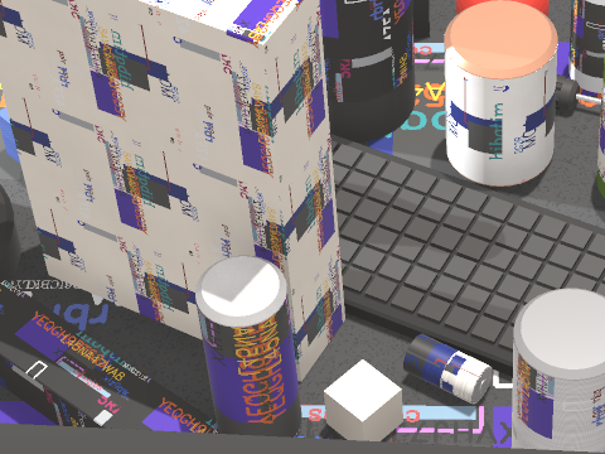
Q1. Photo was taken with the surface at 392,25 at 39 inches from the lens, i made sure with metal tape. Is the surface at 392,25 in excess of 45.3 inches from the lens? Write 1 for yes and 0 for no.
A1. 0

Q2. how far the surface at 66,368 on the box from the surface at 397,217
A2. 7.2 inches

